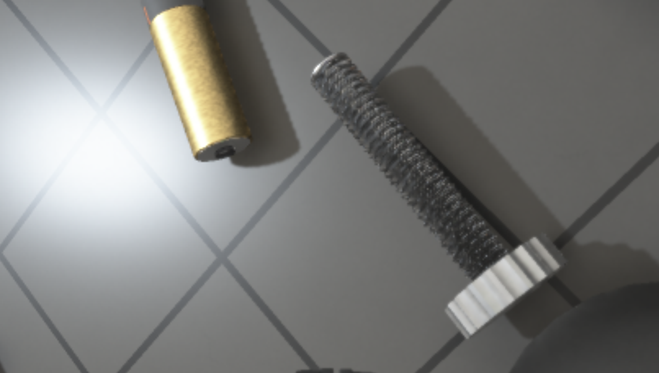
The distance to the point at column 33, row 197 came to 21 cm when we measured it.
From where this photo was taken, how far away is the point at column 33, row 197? The camera is 21 cm from the point at column 33, row 197.
